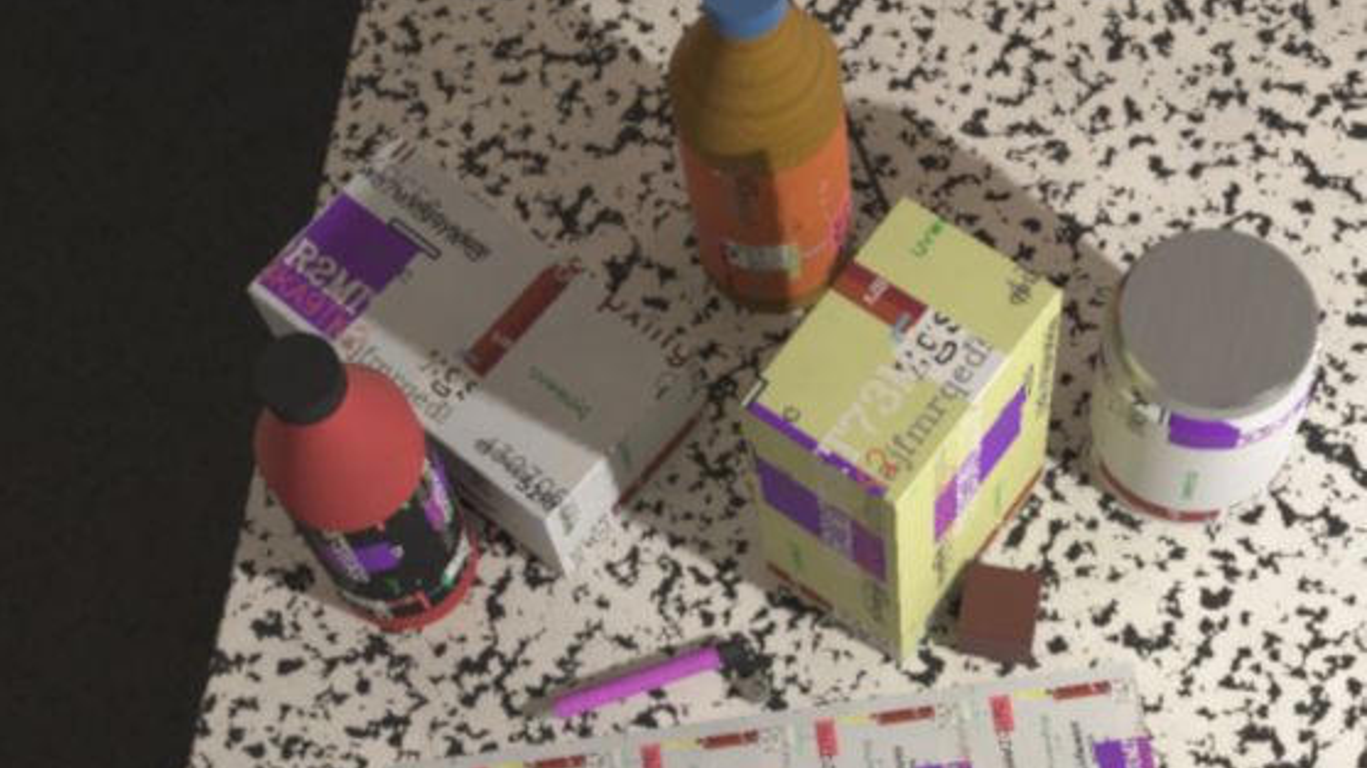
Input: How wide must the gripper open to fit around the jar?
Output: 0.074 metres
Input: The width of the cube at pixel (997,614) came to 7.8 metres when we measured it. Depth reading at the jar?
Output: 0.877 metres
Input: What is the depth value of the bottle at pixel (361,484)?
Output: 0.877 metres
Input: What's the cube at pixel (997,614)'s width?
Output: It looks closer to 0.03 metres, so I'd double-check that 7.8 metres.
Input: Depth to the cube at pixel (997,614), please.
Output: 0.945 metres
